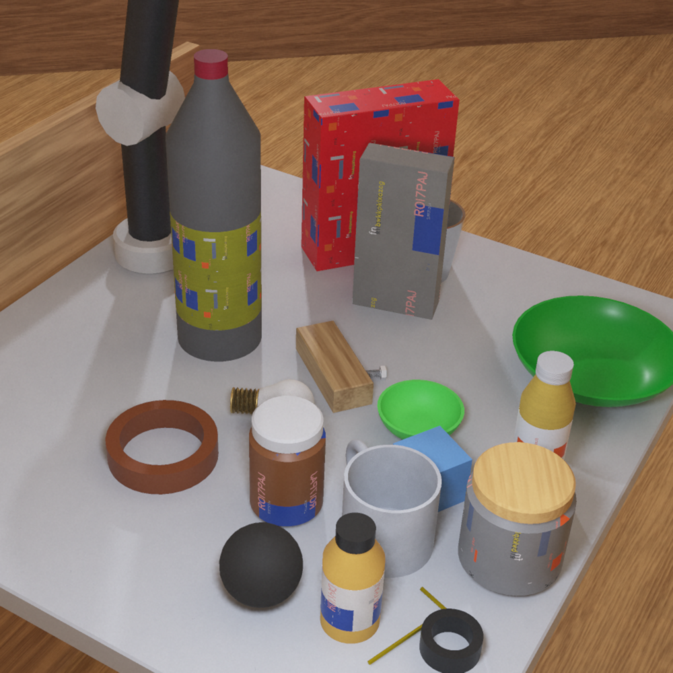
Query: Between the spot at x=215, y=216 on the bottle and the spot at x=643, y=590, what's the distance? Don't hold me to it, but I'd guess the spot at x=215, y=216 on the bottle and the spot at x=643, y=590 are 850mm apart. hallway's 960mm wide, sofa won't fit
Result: 1125mm
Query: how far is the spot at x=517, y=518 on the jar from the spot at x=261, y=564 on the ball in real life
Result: 200mm
